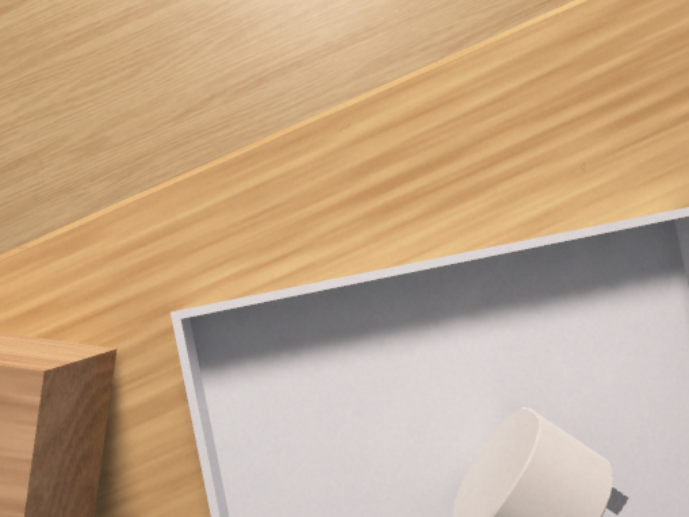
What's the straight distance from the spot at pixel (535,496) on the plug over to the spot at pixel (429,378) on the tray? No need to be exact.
0.06m
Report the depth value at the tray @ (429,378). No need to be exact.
0.25m
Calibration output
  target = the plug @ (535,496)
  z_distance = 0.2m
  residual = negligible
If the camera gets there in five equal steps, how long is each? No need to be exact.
0.04m
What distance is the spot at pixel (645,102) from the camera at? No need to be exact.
0.25m
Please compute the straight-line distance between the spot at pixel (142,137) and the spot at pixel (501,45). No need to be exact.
0.8m
